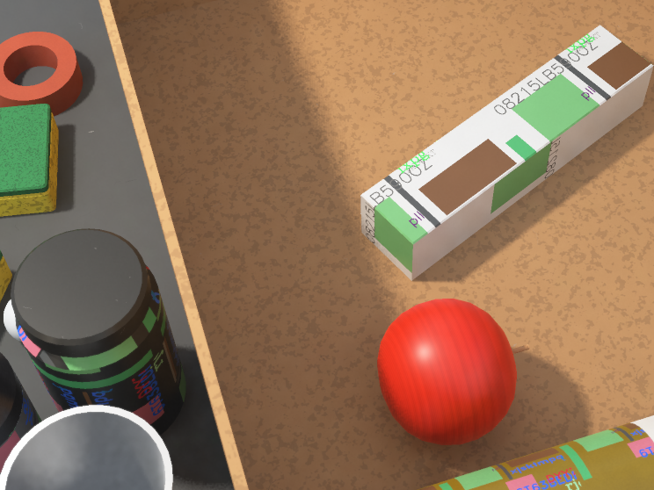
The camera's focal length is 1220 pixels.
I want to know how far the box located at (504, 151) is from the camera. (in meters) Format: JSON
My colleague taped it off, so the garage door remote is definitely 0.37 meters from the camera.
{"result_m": 0.65}
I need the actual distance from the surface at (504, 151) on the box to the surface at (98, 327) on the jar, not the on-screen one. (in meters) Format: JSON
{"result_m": 0.25}
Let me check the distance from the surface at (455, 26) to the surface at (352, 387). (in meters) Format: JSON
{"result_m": 0.25}
